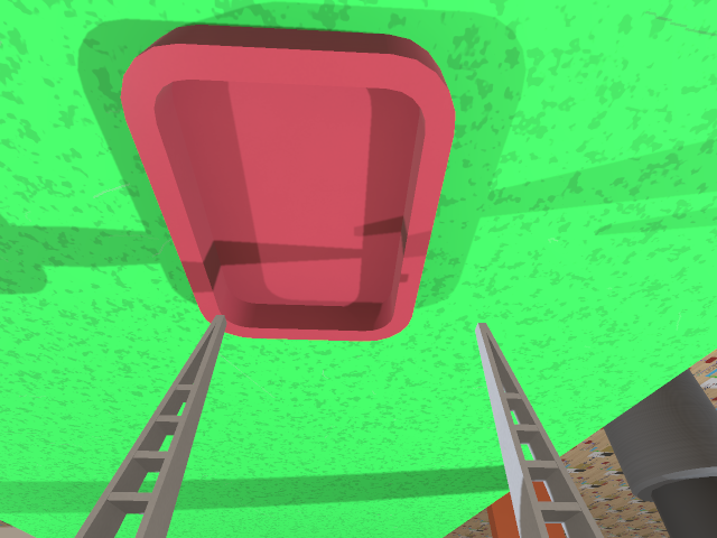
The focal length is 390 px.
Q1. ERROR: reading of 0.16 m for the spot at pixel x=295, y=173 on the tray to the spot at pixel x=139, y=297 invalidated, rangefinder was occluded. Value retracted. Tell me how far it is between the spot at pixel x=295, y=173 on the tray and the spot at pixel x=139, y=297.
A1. 0.106 m

